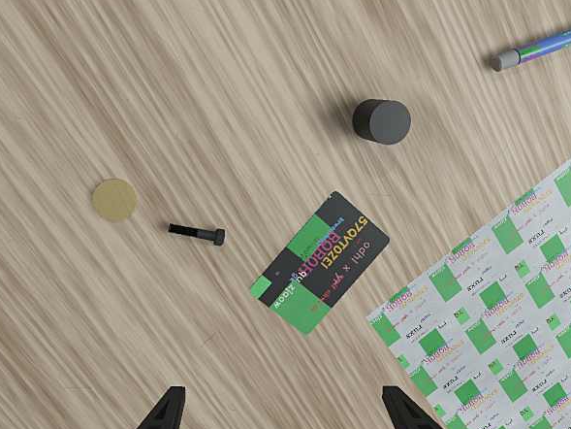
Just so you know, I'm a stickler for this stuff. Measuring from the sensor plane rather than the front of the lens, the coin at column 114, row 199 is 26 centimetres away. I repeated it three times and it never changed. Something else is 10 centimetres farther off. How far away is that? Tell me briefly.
That would be 36 centimetres.
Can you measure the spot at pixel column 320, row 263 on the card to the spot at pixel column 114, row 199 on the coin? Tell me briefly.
Straight line: 12 centimetres.
